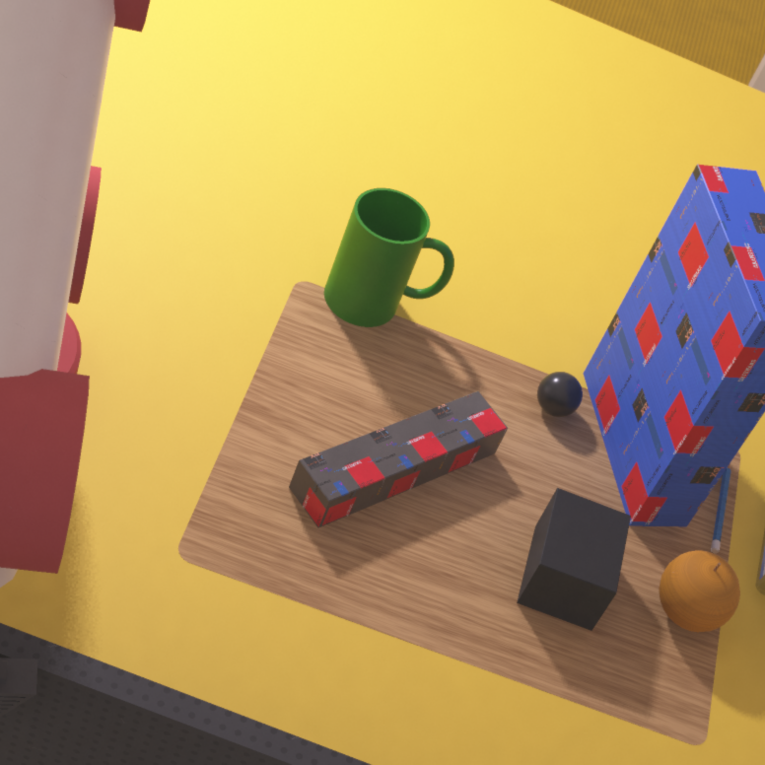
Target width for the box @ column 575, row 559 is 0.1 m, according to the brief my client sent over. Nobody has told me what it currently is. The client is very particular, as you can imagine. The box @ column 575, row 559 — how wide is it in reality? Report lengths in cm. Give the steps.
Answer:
Distance from the camera ≈ 136.5 cm
Opposite edges: (531, 543), (619, 575)
Apparent size = √((619 − 531)² + (575 − 543)²) = 94 px
Focal length ≈ 1630 px
Physical size = distance from the camera × apparent size / focal length = 136.5 × 94 / 1630 = 7.9 cm
